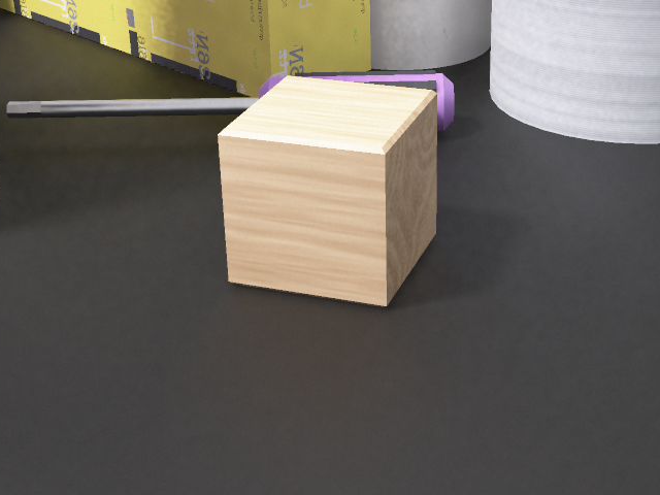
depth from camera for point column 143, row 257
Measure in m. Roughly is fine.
Roughly 0.31m.
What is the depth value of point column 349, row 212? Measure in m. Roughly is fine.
The depth is 0.27m.
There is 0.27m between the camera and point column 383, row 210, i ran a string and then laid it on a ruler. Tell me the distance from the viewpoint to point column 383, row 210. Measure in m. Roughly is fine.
0.27m.
